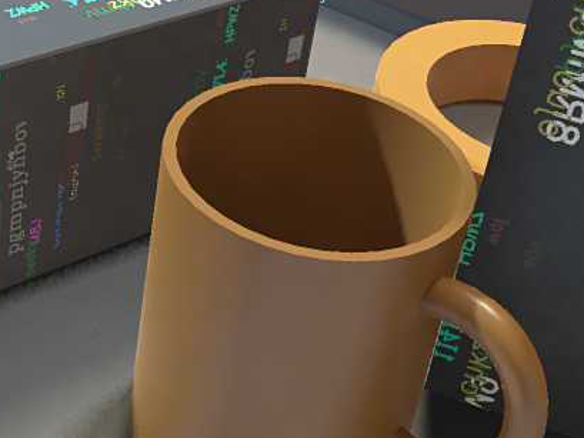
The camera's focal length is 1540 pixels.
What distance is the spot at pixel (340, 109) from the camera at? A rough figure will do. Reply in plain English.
0.4 metres.

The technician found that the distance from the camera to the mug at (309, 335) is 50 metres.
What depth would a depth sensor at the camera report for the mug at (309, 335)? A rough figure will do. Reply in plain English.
I think there's been a mix-up: it looks like 0.35 metres, not 50 metres.

